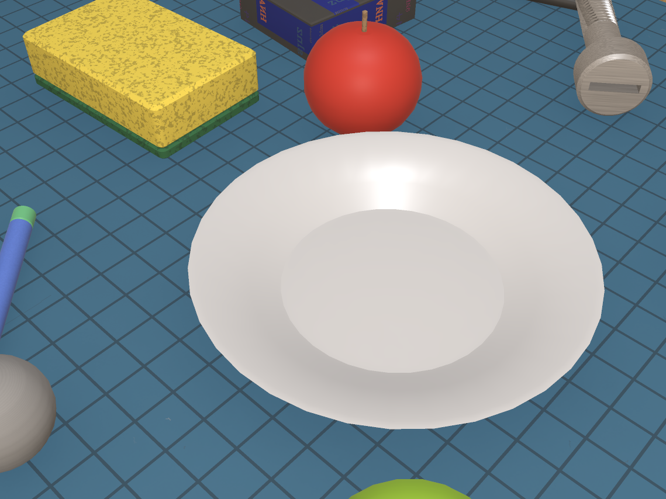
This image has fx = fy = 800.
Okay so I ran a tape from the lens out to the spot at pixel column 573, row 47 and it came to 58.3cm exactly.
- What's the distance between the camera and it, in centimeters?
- 58.3cm
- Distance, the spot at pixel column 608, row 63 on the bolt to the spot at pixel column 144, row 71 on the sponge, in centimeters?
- 28.4cm
